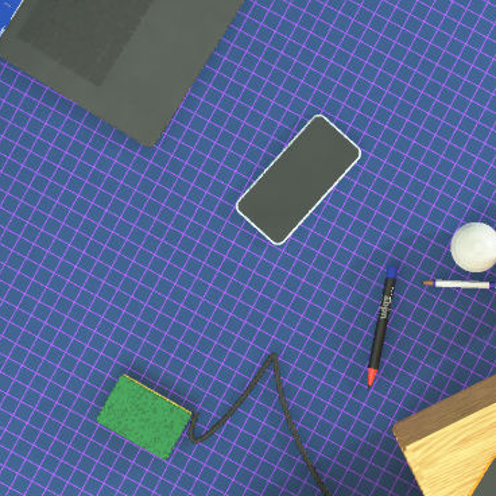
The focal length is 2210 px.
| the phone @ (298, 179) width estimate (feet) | 0.2 |
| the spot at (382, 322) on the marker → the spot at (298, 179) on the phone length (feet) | 0.6 |
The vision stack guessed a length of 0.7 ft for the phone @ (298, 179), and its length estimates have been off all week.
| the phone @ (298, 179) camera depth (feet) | 8.3 |
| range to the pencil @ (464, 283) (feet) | 8.3 |
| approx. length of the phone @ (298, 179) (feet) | 0.5 |
